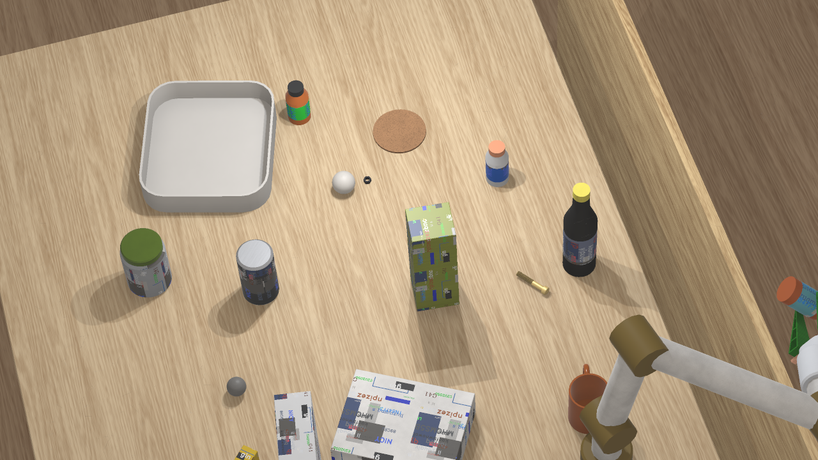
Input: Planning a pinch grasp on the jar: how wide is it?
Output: 0.08 meters or so.
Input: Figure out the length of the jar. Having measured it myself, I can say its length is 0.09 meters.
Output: 0.09 meters.
